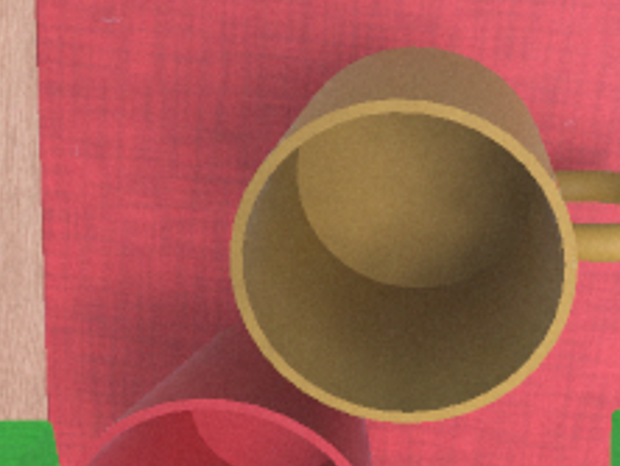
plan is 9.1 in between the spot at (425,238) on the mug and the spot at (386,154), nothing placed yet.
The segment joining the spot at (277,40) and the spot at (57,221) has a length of 4 in.
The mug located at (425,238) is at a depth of 11.6 in.
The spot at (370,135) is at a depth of 11.2 in.
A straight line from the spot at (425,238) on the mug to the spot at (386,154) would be 1.2 in long.
